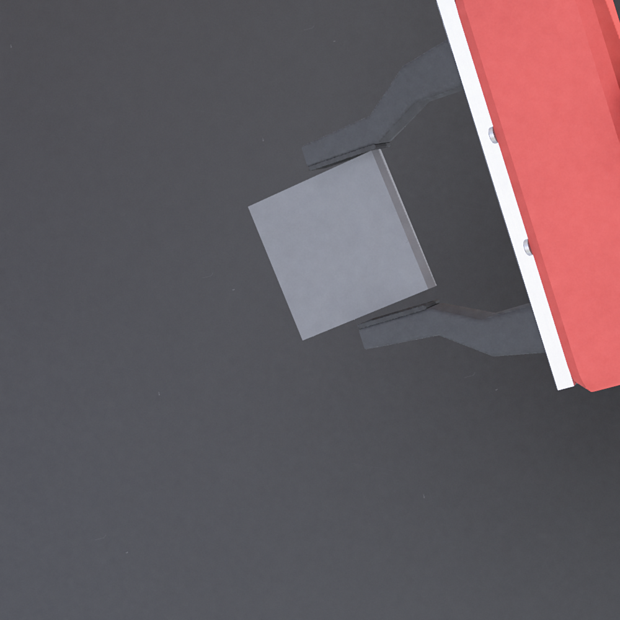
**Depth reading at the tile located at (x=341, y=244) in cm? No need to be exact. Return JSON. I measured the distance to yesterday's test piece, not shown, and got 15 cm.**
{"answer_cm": 53}

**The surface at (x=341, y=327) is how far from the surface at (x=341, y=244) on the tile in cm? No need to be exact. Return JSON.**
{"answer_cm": 98}

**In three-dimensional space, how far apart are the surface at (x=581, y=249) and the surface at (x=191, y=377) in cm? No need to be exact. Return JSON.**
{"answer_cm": 103}

